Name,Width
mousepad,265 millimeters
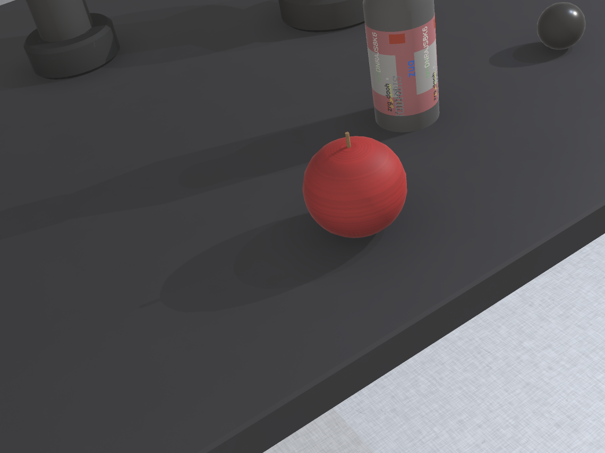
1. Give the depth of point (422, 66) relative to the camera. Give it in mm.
Estimated at 557 millimeters.
